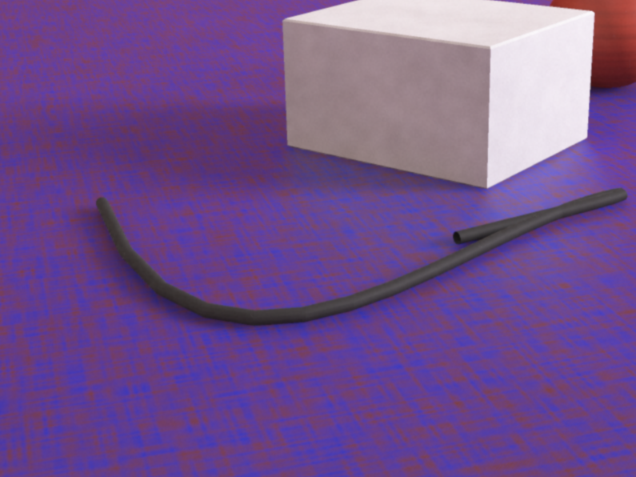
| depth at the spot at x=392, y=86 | 46 centimeters |
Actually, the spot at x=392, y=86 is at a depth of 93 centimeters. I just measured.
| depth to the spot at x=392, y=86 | 93 centimeters |
